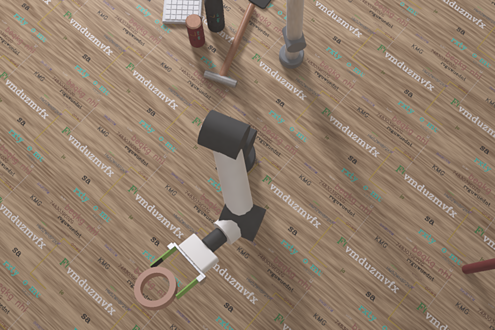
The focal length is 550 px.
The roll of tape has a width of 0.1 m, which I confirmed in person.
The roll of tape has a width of 0.1 m.
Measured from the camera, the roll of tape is 1.3 m away.
